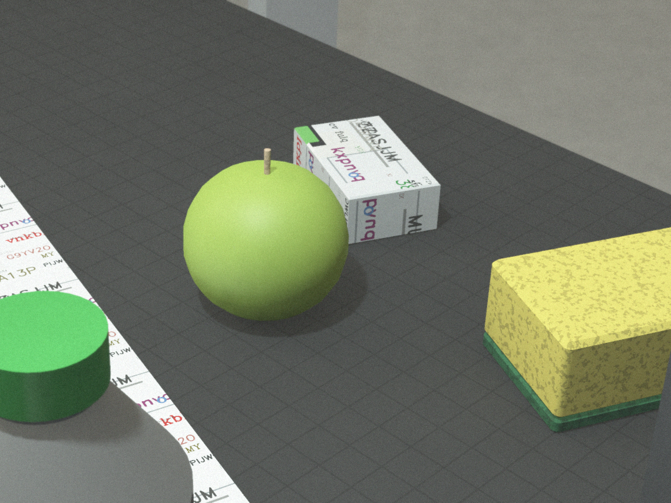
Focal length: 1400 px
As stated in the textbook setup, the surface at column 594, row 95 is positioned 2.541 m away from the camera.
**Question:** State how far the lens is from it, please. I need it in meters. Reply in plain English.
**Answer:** The answer is 2.541 m.

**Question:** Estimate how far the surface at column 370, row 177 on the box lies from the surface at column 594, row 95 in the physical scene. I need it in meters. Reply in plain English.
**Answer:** It comes to 1.997 m.

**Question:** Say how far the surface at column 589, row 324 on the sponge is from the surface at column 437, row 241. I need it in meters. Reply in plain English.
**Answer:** It comes to 0.131 m.

